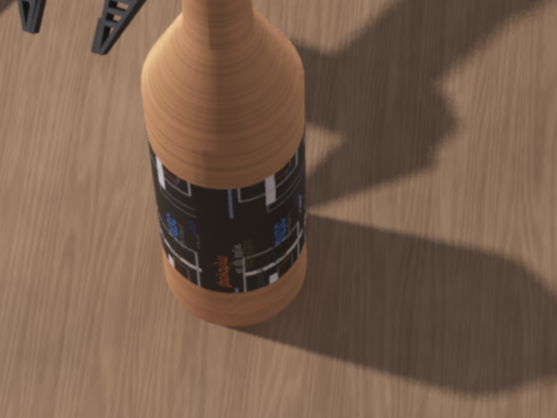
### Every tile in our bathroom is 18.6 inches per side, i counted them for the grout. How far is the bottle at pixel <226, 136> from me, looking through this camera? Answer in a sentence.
The camera is separated from the bottle at pixel <226, 136> by 41.2 inches.

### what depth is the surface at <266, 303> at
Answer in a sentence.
The range from the camera to the surface at <266, 303> is 47.2 inches.

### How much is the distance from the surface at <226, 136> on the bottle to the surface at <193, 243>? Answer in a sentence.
A straight line from the surface at <226, 136> on the bottle to the surface at <193, 243> would be 4.3 inches long.

